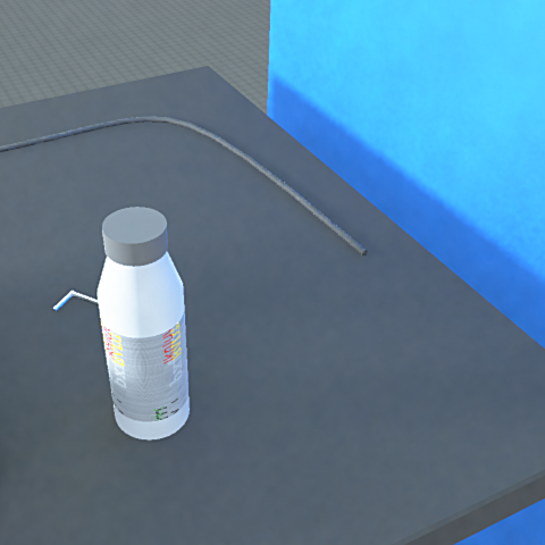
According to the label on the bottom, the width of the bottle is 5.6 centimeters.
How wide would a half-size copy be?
2.8 centimeters

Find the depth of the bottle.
50.1 centimeters

